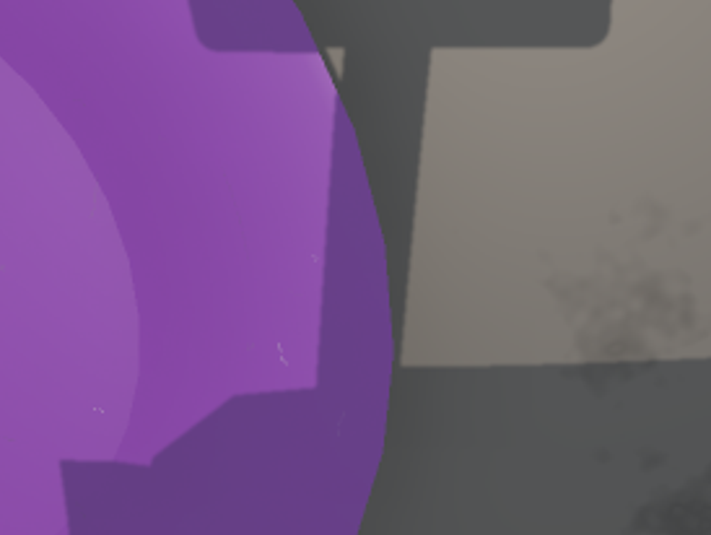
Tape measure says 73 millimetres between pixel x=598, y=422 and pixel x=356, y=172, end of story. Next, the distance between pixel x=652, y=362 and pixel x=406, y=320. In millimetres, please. 49
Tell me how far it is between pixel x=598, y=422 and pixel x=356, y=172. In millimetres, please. 73
